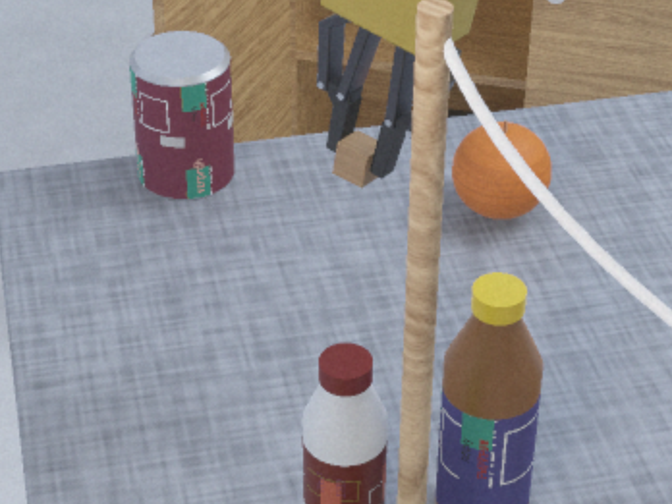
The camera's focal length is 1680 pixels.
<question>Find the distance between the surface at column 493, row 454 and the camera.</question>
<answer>Roughly 37.6 in from the viewpoint.</answer>
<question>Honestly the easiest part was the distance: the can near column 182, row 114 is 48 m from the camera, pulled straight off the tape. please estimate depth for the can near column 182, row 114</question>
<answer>About 48.1 in, going by the photo. Is 48 m a typo?</answer>
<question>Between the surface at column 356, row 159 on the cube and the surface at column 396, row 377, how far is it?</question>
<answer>That's roughly 6.8 in.</answer>
